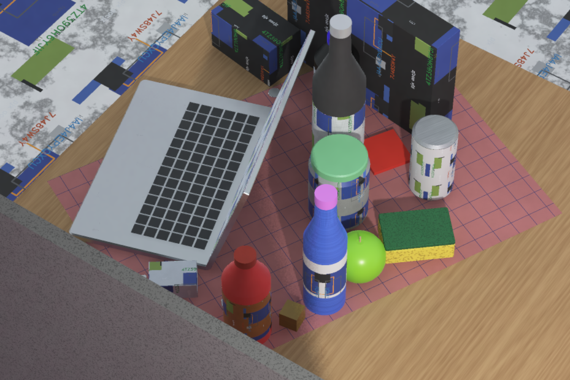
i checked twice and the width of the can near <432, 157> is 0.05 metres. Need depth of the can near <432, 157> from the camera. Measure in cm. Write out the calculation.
Actual size ≈ 5.0 cm (given)
Edges: (410, 156), (455, 159)
Size in pixels = √((455 − 410)² + (159 − 156)²) = 45 px
Focal length ≈ 1830 px
Depth = focal length × actual size / size in pixels = 1830 × 5.0 / 45 = 203.3 cm
